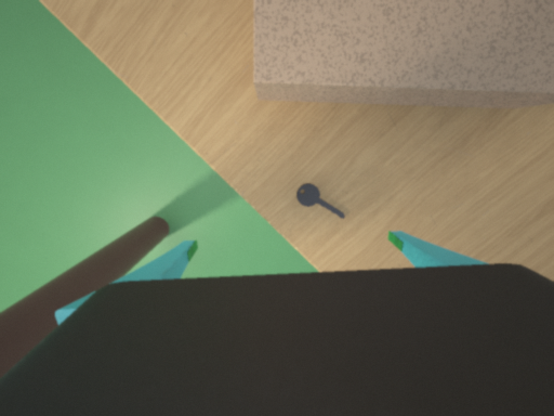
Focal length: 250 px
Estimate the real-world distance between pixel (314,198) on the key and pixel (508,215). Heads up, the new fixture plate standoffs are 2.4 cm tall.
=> 18.6 cm
